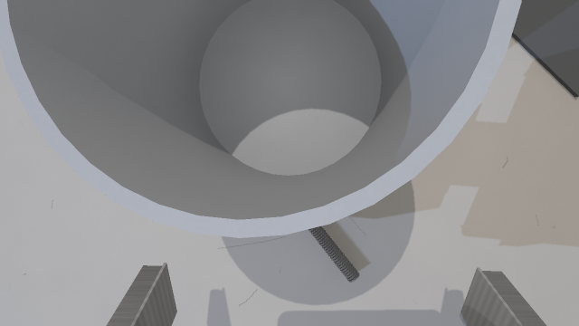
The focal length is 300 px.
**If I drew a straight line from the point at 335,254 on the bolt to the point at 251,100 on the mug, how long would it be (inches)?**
3 in.

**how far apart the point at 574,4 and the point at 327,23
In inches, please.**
3.9 in.

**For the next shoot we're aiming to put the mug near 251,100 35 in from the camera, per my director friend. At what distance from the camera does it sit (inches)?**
5.2 in.

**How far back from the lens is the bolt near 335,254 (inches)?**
5.1 in.

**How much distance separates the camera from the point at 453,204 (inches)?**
5.1 in.

